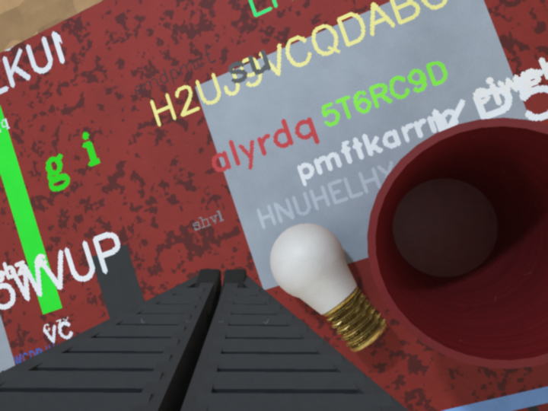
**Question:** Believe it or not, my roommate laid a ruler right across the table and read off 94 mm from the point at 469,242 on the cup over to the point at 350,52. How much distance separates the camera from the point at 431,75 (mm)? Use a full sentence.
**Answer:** The depth of the point at 431,75 is 170 mm.

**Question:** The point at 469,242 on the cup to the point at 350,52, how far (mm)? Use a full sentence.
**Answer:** In the real scene, the point at 469,242 on the cup and the point at 350,52 are separated by 94 mm, point to point.

